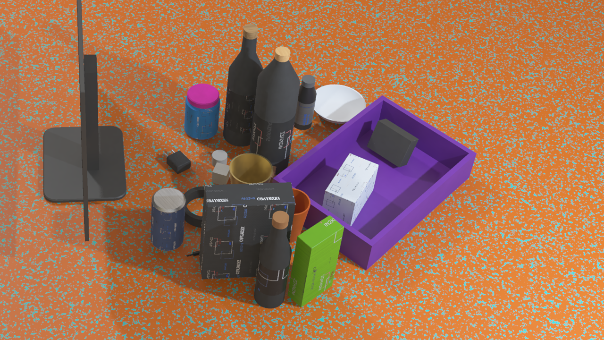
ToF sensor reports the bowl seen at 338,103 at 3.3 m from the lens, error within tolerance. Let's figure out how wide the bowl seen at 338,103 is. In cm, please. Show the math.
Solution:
Depth = 330.0 cm (as stated)
Endpoints: (315, 102), (365, 106)
Apparent size = sqrt((365 - 315)^2 + (106 - 102)^2) = 50 px
Focal length: about 1140 px
True size = depth * apparent size / focal length = 330.0 * 50 / 1140 = 14.5 cm
